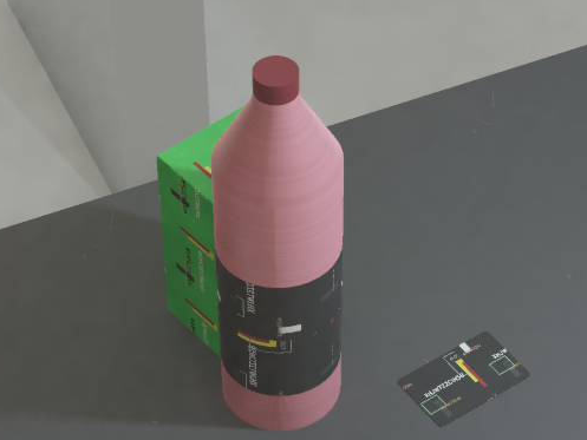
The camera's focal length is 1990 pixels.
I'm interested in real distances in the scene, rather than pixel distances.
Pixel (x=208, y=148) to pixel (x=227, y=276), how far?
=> 0.11 m
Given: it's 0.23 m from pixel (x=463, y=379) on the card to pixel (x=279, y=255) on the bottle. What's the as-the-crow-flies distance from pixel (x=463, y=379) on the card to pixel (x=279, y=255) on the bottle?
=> 0.23 m
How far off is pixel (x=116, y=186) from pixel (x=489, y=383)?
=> 1.46 m
